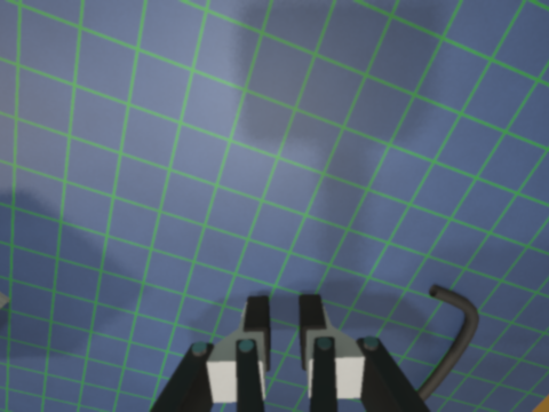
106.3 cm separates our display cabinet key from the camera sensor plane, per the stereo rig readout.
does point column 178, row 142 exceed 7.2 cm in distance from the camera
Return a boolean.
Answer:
True
